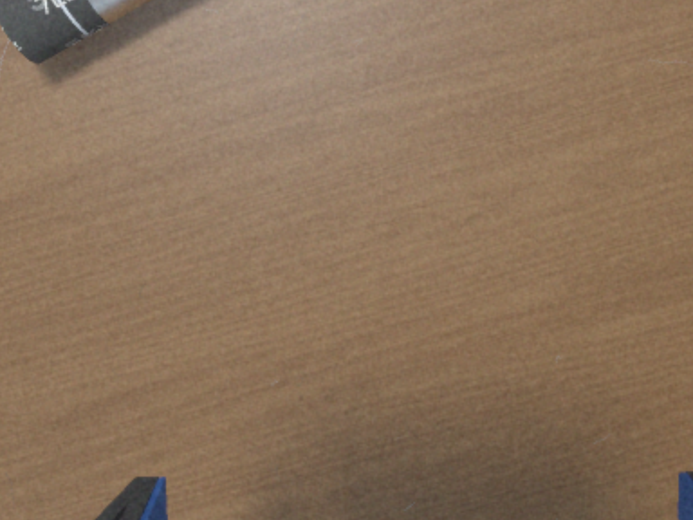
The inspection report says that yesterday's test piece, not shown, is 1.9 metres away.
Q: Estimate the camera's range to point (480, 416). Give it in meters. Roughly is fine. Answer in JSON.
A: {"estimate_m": 0.25}
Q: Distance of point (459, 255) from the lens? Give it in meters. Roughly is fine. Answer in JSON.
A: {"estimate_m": 0.24}
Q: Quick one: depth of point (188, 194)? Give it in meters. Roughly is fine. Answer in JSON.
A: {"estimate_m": 0.23}
